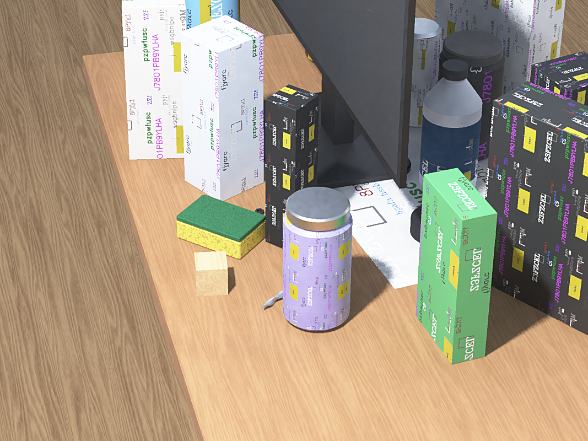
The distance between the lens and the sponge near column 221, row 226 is 1.94 m.
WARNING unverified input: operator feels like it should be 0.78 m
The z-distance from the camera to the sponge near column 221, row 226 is 1.94 m.
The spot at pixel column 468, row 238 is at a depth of 1.7 m.
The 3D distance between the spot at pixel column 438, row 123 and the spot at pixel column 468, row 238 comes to 0.33 m.
